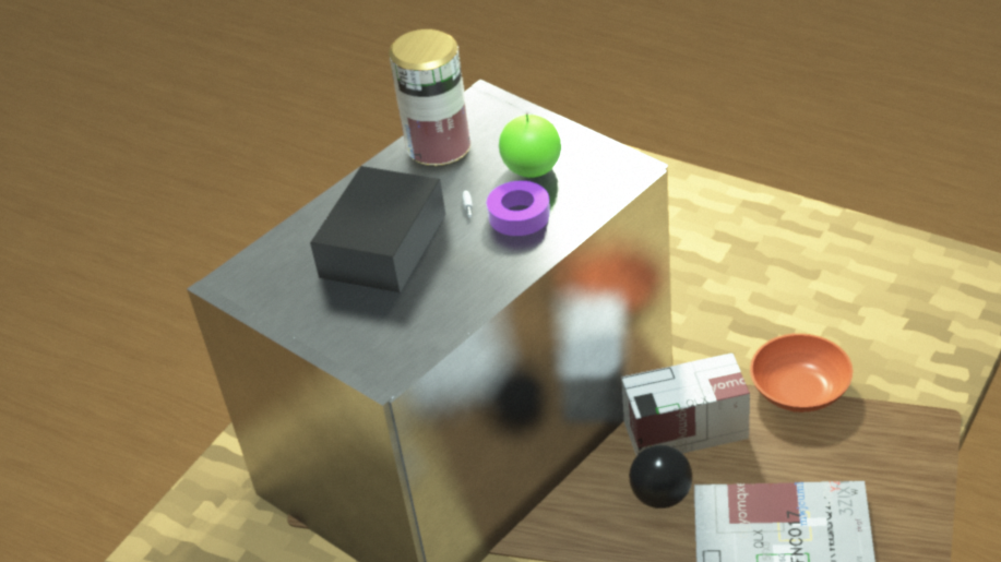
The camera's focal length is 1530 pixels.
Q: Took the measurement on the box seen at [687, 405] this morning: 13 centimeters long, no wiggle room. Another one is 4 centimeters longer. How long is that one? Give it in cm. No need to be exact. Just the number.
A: 17
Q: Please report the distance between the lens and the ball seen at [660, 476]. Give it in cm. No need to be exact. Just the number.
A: 152
